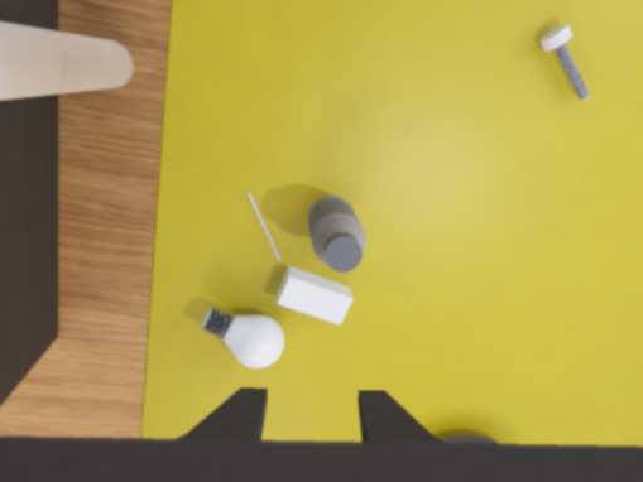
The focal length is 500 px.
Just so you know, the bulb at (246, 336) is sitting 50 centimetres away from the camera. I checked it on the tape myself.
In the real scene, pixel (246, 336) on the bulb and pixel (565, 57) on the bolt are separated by 40.4 centimetres, point to point.
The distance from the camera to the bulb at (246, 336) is 50 centimetres.
